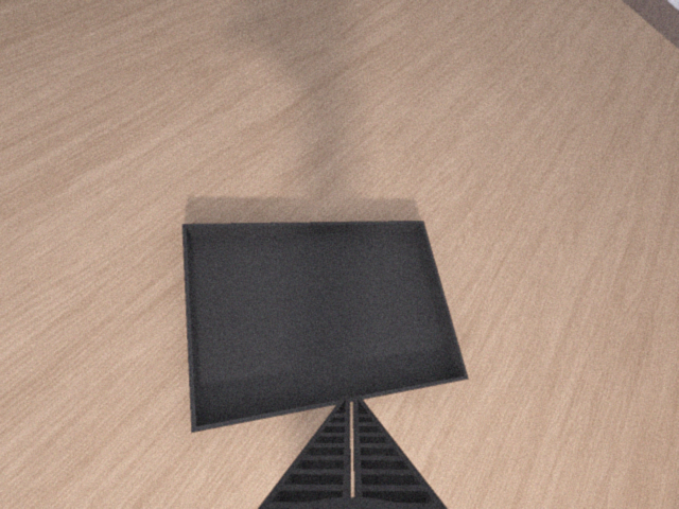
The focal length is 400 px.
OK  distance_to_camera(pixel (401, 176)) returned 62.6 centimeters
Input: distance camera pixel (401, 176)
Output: The distance between the lens and pixel (401, 176) is 62.6 centimeters.
